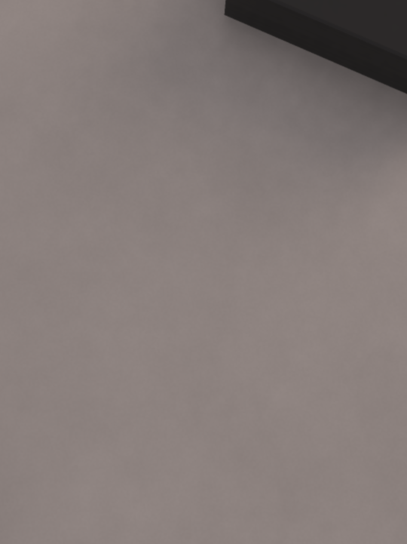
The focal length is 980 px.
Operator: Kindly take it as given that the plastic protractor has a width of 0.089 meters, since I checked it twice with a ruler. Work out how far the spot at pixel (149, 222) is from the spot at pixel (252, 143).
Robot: 0.043 meters
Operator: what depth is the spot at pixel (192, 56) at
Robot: 0.326 meters
